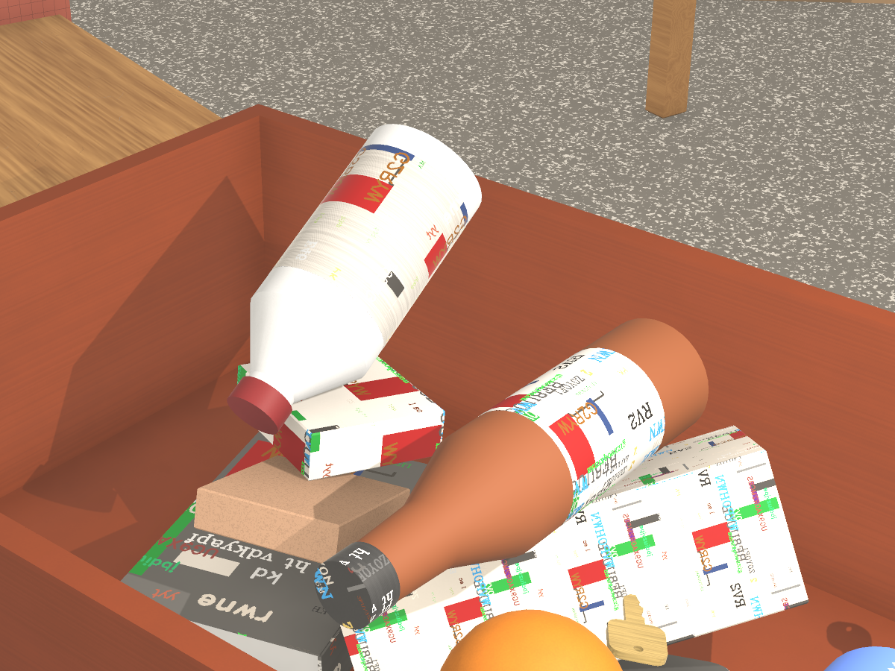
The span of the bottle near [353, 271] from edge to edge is 0.068 meters.
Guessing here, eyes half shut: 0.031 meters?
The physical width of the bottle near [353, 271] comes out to 0.068 meters.
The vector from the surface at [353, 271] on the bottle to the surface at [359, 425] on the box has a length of 0.076 meters.
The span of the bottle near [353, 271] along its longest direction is 0.176 meters.
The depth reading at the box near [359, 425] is 0.84 meters.
